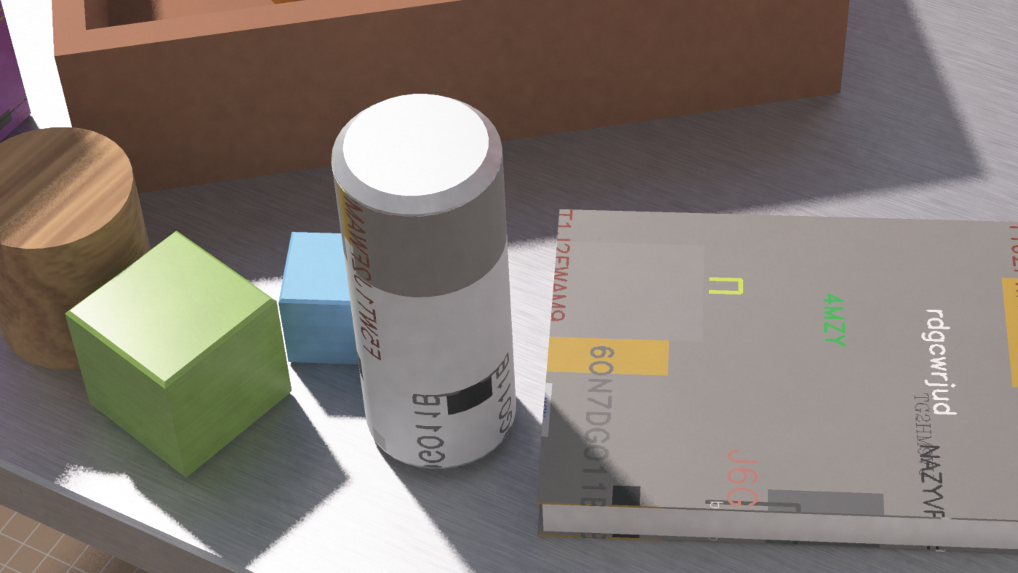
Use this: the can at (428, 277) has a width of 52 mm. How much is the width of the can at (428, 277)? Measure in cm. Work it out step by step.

Actual size = 5.2 cm (from the question)
No estimate is needed, so the answer is 5.2 cm.
